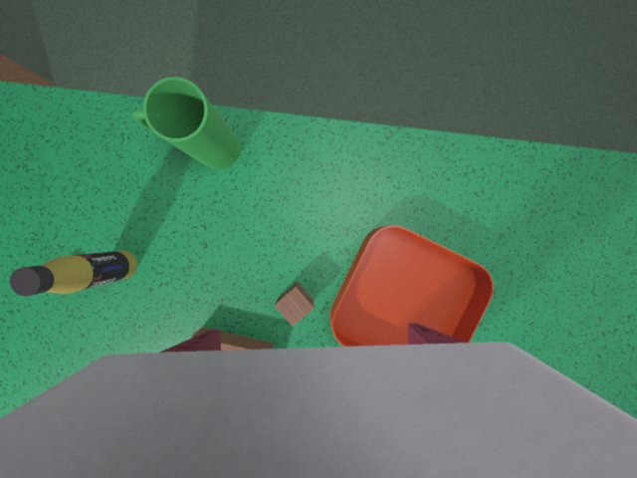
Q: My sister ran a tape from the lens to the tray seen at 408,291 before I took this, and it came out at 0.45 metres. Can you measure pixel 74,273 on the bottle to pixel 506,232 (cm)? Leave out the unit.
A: 72.7
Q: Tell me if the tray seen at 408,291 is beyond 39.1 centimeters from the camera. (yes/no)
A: Yes
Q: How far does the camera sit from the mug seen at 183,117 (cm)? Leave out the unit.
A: 36.7
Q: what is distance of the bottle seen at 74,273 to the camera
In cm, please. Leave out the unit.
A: 32.6
